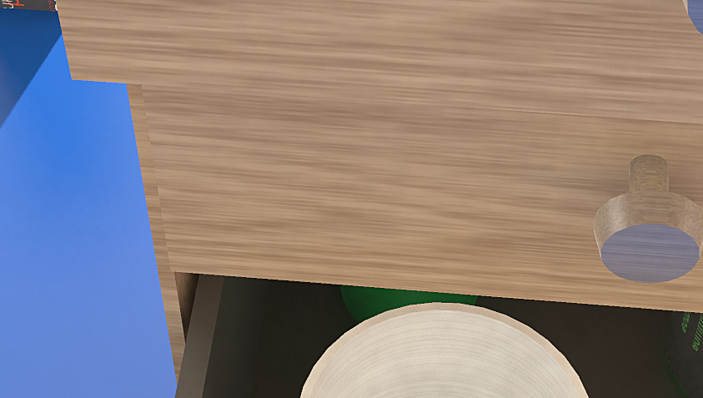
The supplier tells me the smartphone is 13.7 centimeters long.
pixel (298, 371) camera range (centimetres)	60.7
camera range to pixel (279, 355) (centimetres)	61.2
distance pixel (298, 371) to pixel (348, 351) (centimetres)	8.6
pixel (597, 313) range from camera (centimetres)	62.3
